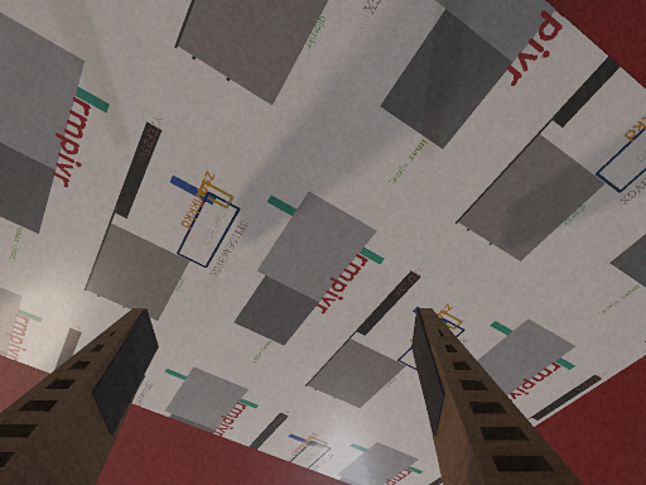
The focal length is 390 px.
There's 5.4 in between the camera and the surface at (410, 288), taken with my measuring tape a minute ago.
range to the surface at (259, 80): 4 in.
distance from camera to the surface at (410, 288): 5.4 in.
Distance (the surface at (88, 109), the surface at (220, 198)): 1.7 in.
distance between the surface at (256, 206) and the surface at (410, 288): 2.4 in.
